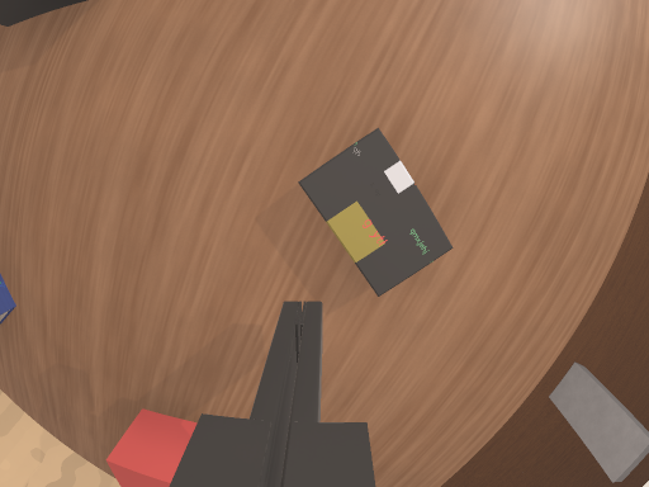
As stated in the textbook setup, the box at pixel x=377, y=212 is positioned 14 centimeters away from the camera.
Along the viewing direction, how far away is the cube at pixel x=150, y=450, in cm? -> 17 centimeters
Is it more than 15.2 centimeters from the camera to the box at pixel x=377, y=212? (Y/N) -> N
